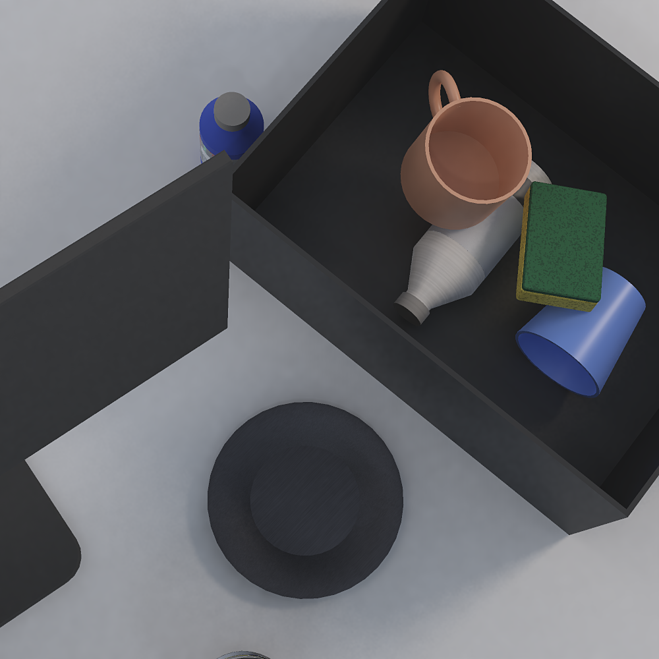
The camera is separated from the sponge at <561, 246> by 111 centimeters.
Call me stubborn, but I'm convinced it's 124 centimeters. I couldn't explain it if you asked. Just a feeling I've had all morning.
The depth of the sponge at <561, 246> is 111 centimeters.
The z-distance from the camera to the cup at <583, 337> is 111 centimeters.
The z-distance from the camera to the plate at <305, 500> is 114 centimeters.
